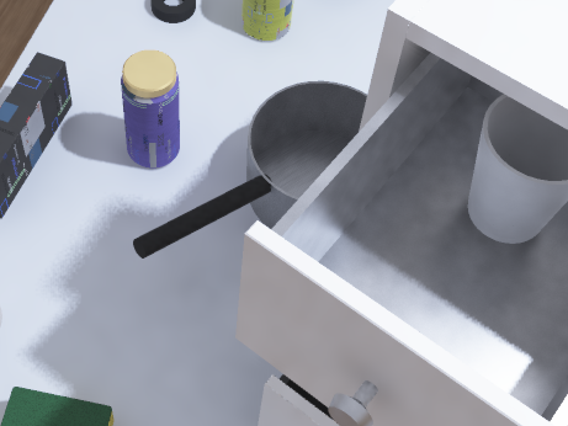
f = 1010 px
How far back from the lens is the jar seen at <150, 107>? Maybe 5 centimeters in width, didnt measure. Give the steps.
Actual span ≈ 6.2 cm
Edge pixels: (123, 109), (179, 107)
Span in the image = √((179 - 123)² + (109 - 107)²) = 56 px
Depth = focal length × actual span / span in the image = 1010 × 6.2 / 56 = 111.8 cm
